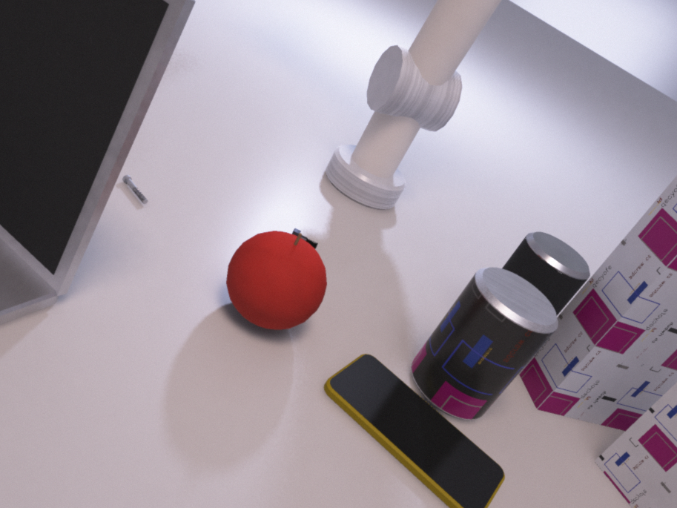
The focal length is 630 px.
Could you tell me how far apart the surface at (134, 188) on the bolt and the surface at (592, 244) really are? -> Around 770 millimetres.
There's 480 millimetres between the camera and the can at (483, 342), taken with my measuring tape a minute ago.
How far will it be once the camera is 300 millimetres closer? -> 180 millimetres.
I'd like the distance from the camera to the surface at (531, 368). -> Around 605 millimetres.
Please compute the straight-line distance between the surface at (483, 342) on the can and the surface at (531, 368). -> Around 151 millimetres.
